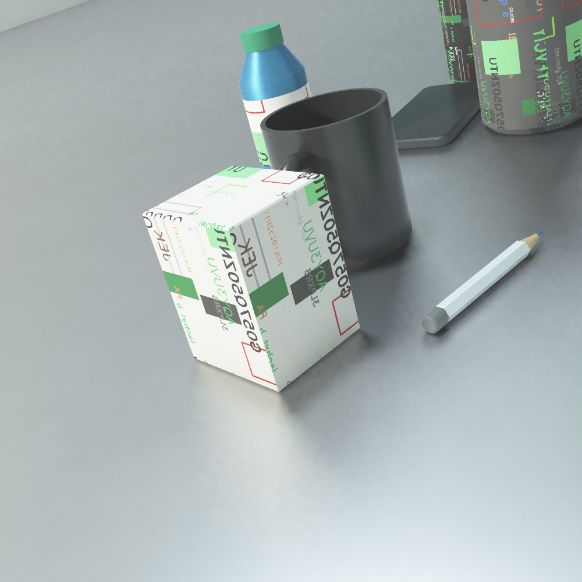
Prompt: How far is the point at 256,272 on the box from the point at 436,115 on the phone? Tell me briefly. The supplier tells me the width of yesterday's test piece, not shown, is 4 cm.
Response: Close to 35.2 cm.

